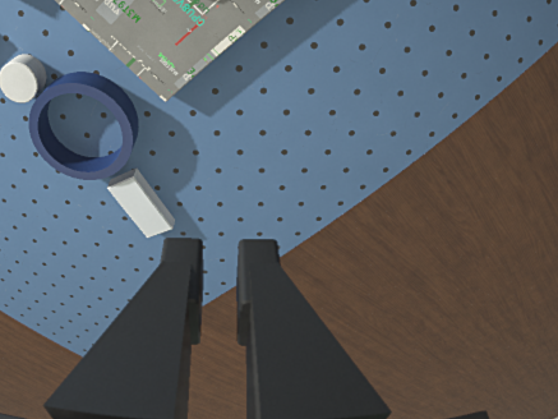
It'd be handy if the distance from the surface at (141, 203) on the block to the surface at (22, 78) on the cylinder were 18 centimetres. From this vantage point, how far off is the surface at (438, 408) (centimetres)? 235 centimetres.
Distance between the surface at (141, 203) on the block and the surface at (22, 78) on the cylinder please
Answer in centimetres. 16 centimetres.
